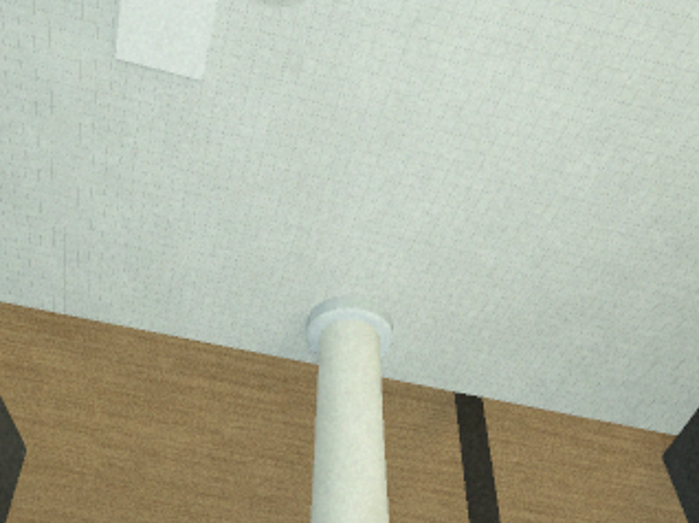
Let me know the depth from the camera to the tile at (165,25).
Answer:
Around 20.2 inches
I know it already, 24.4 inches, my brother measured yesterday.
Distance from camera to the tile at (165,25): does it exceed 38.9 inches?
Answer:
No
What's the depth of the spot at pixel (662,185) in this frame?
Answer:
Around 29.7 inches
